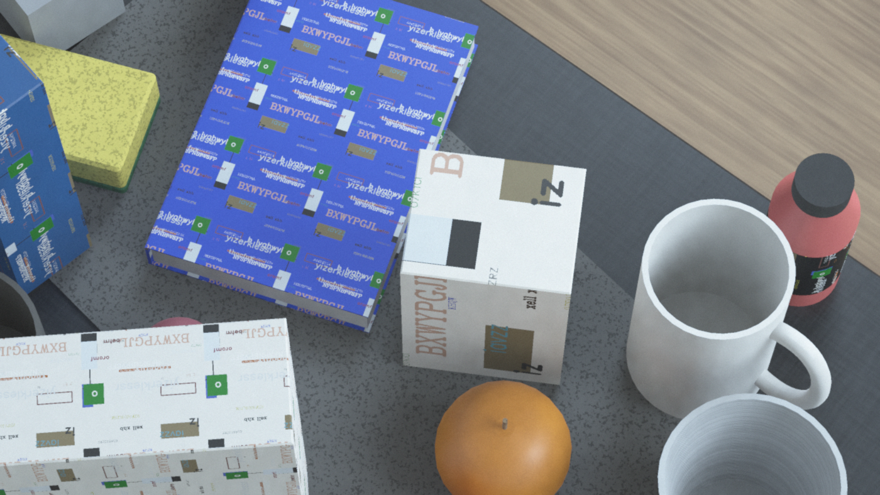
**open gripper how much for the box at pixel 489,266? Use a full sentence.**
The true width of the box at pixel 489,266 is 8 centimetres.

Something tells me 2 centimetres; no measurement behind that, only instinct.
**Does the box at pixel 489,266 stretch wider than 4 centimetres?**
Yes.

